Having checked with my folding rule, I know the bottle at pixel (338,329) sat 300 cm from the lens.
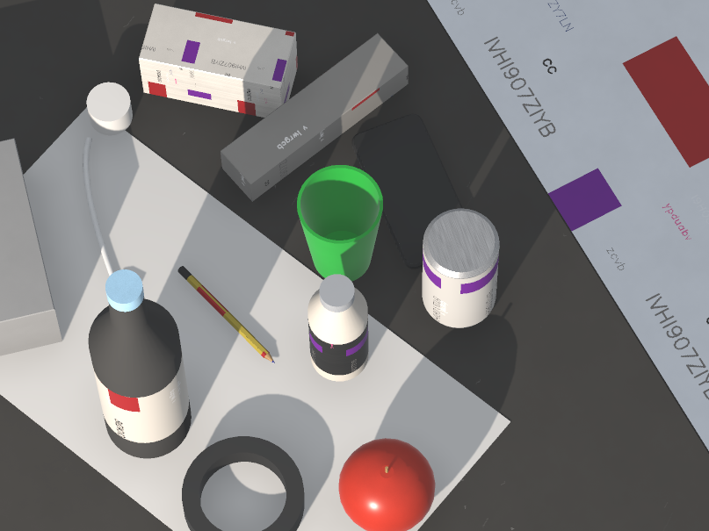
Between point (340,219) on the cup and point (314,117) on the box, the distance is 10 cm.
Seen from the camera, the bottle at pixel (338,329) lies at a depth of 300 cm.
